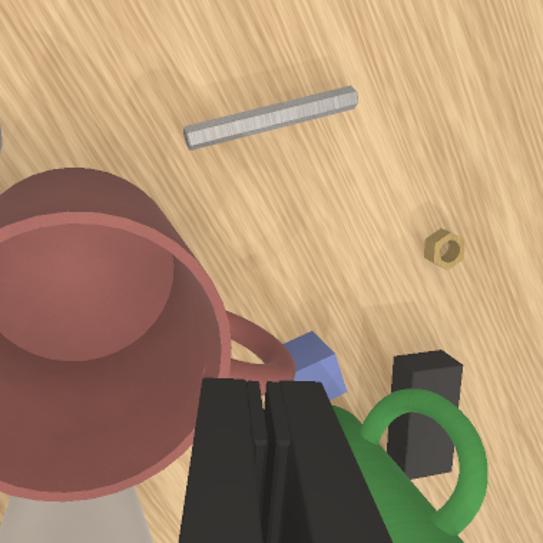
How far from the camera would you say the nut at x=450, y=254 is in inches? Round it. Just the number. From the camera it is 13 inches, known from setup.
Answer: 13
